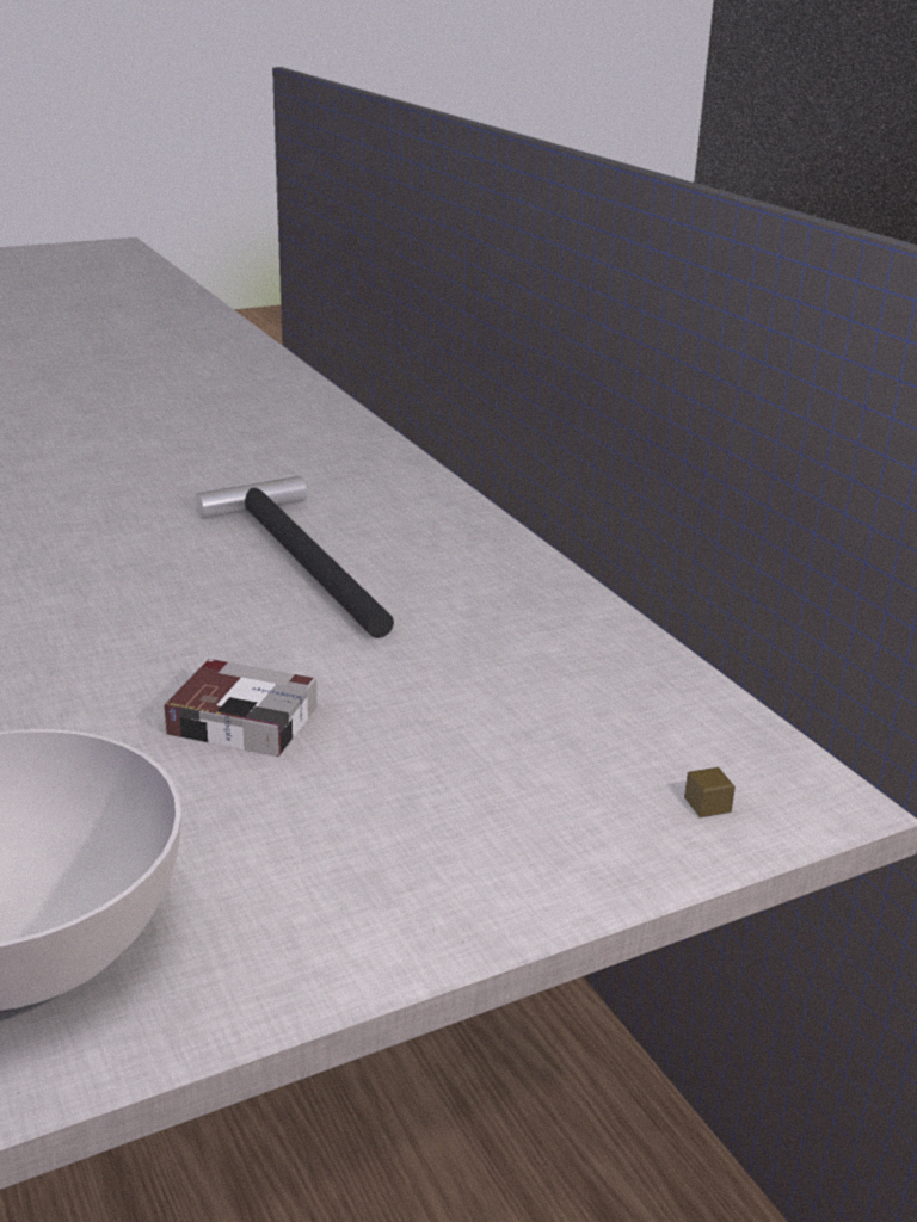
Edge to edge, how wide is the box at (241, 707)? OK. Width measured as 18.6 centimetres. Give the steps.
True size = 18.6 cm (given)
So the width is 18.6 cm.
